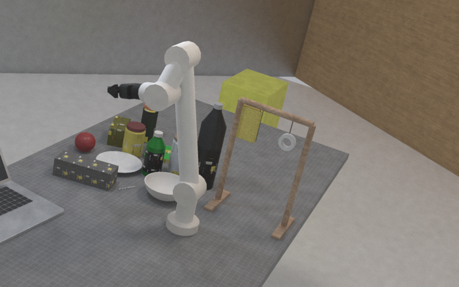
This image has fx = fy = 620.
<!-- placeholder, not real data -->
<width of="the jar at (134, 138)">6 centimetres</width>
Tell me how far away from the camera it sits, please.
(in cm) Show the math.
Real size ≈ 7.2 cm
Edge pixels: (124, 137), (143, 140)
Size in the image = sqrt((143 - 124)^2 + (140 - 137)^2) = 19 px
Depth = focal length * real size / size in the image = 620 * 7.2 / 19 = 234.9 cm
